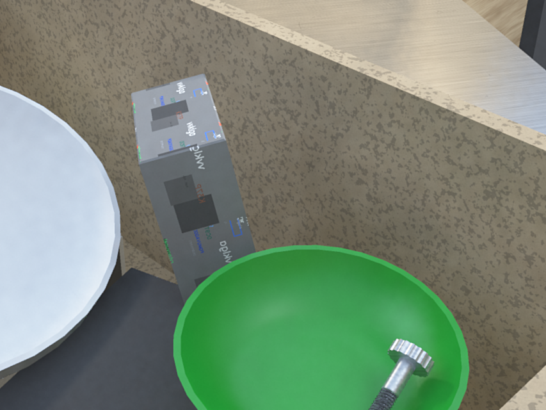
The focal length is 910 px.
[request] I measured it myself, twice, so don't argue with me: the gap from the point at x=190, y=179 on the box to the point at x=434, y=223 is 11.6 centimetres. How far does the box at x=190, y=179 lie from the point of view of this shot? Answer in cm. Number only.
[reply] 36.9
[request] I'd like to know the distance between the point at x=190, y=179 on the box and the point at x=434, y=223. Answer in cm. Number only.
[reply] 11.6
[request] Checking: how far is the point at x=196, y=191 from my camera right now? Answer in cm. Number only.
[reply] 37.2
